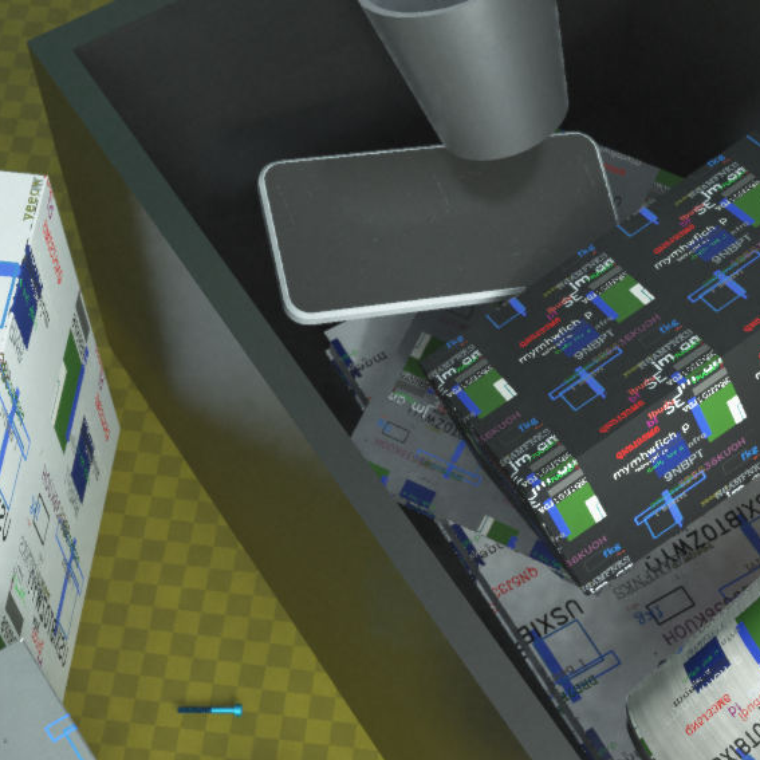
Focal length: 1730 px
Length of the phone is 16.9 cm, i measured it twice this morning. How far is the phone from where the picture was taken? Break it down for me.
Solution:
Actual span = 16.9 cm (given)
Edge pixels: (270, 245), (613, 202)
Span in pixels = √((613 − 270)² + (245 − 202)²) = 346 px
Distance = focal length × actual span ÷ span in pixels = 1730 × 16.9 ÷ 346 = 84.5 cm
